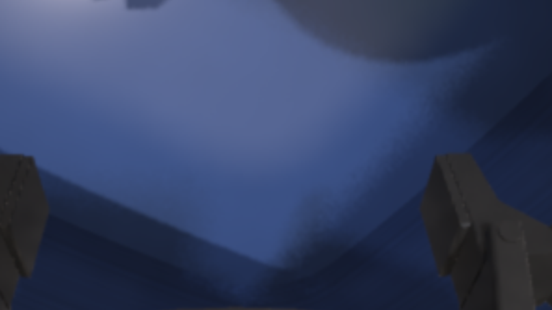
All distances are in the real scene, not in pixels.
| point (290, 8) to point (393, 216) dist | 98 millimetres |
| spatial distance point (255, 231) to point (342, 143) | 54 millimetres |
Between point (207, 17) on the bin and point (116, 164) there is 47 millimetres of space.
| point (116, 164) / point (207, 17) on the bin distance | 47 millimetres |
